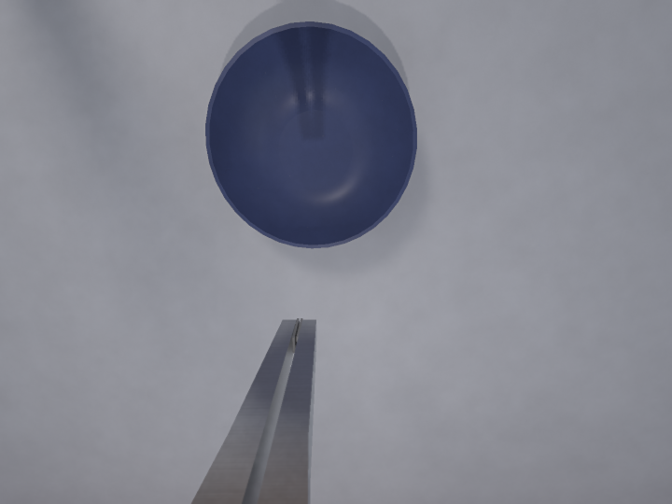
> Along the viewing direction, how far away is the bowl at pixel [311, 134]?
25.2 centimeters
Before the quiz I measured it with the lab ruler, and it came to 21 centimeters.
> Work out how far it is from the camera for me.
21 centimeters
